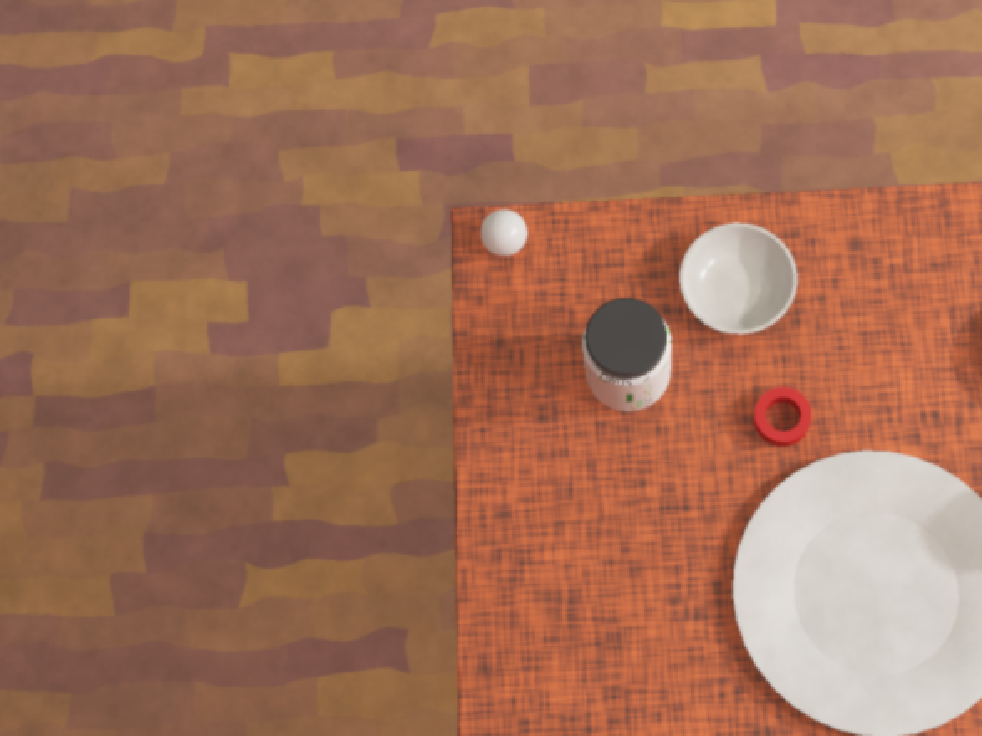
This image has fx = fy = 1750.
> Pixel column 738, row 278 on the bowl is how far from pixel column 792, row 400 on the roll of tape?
In the real scene, pixel column 792, row 400 on the roll of tape and pixel column 738, row 278 on the bowl are separated by 0.13 meters, point to point.
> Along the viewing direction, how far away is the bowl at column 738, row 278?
The camera depth at the bowl at column 738, row 278 is 1.63 meters.
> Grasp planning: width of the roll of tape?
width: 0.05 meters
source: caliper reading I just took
In reality, the roll of tape is 0.05 meters wide.
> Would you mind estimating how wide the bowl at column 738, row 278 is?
The width of the bowl at column 738, row 278 is 0.11 meters.
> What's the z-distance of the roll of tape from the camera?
Measured from the camera, the roll of tape is 1.6 meters away.
